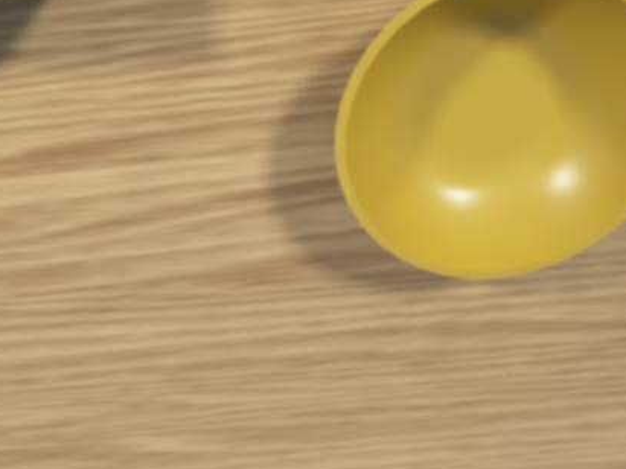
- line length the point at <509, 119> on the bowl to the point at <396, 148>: 4 cm
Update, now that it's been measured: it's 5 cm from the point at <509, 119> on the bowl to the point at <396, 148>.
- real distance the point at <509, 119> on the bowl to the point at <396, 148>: 5 cm
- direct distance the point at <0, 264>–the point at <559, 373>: 30 cm
